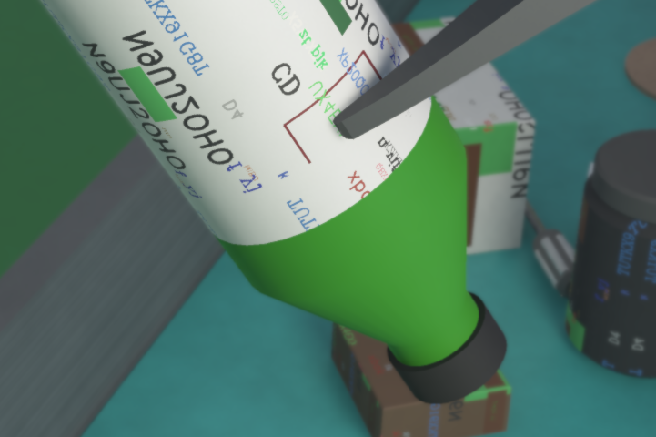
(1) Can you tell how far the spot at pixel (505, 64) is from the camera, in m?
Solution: The distance from the camera to the spot at pixel (505, 64) is 1.176 metres.
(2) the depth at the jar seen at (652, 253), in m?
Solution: Relative to the camera, the jar seen at (652, 253) sits at a depth of 0.846 metres.
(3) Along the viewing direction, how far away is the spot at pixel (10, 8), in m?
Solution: The distance between the lens and the spot at pixel (10, 8) is 2.76 metres.
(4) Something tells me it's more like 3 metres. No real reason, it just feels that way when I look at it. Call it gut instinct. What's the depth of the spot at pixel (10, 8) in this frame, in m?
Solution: The spot at pixel (10, 8) is at a depth of 2.76 metres.
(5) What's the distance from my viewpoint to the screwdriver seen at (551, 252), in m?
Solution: Measured from the camera, the screwdriver seen at (551, 252) is 0.956 metres away.
